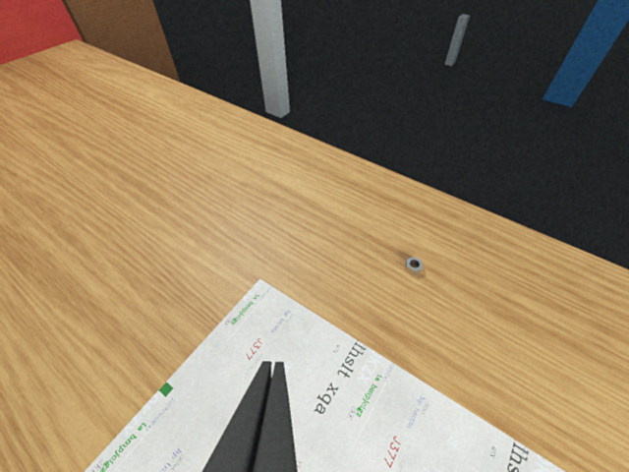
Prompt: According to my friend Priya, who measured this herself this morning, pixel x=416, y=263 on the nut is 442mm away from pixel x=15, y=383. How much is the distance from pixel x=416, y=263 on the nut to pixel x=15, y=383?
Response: 442mm

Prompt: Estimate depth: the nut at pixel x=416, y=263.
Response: 391mm

